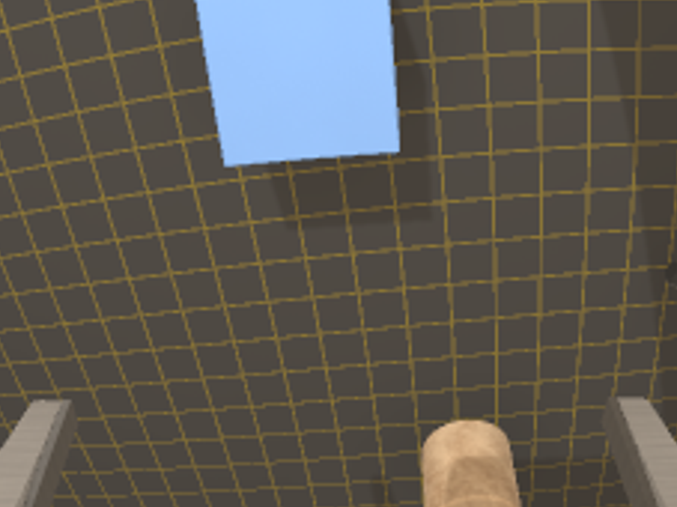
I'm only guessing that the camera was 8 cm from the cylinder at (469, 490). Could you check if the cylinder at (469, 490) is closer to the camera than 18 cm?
No
